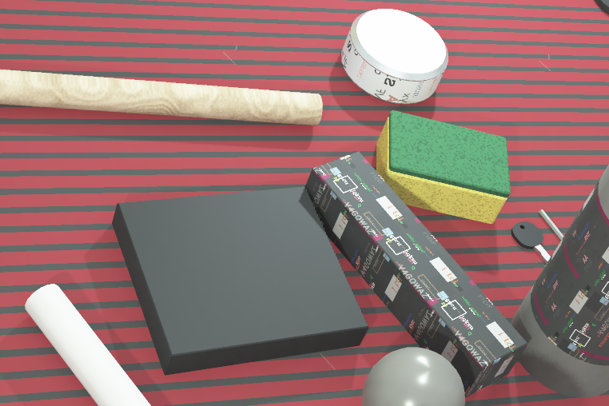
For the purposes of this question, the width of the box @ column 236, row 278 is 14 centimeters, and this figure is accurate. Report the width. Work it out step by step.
Actual size ~ 14.0 cm, as given
So the width is 14.0 cm.
